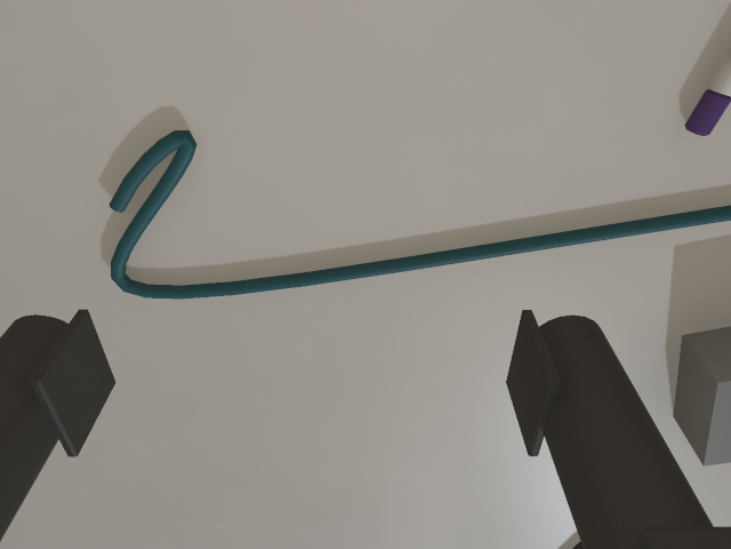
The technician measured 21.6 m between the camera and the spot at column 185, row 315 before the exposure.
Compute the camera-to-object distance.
21.6 m can't be right. It looks like about 21.6 cm.
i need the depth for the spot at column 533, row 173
18 cm
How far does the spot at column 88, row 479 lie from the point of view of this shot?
28 cm
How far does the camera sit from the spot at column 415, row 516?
29.9 cm
